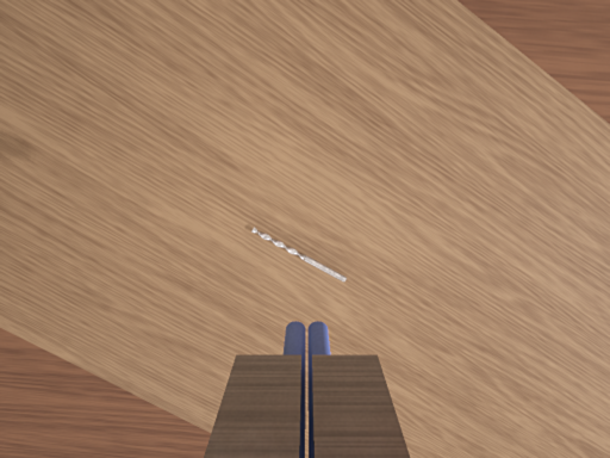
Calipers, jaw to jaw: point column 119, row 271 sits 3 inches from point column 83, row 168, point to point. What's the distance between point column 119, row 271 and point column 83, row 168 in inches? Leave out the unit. 3
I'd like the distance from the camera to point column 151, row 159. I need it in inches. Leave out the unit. 8.6
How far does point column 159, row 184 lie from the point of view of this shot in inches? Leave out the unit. 8.8
